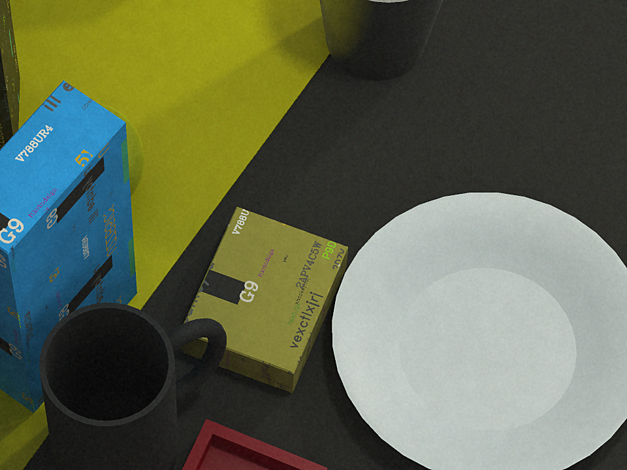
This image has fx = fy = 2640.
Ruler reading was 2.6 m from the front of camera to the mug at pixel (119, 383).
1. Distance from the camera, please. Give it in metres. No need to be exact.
2.6 m
